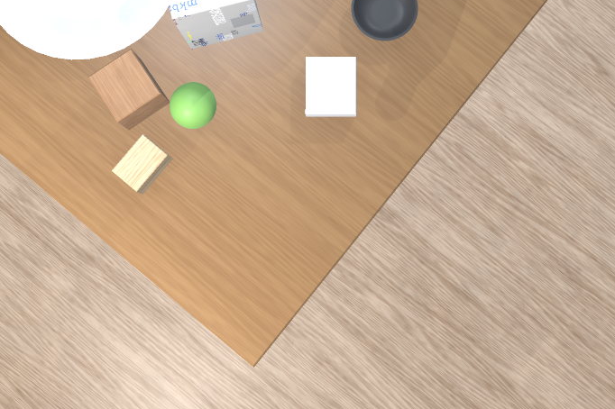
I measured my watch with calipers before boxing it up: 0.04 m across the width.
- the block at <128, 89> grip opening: 0.06 m
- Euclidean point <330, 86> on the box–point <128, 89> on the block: 0.24 m
